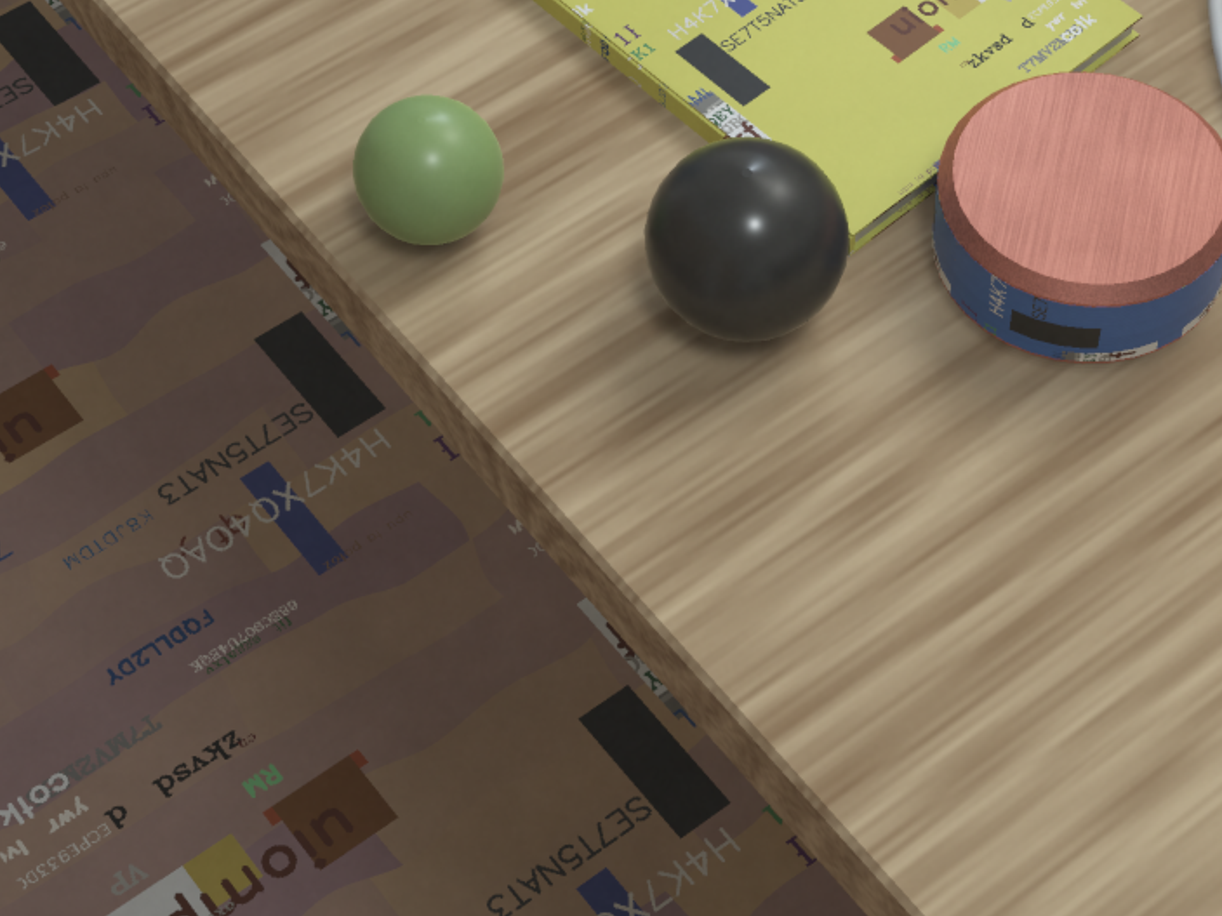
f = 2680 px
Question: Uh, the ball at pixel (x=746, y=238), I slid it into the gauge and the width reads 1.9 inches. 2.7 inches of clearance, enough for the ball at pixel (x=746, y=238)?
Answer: Yep

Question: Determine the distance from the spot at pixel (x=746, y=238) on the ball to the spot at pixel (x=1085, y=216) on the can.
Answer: Roughly 3.3 inches

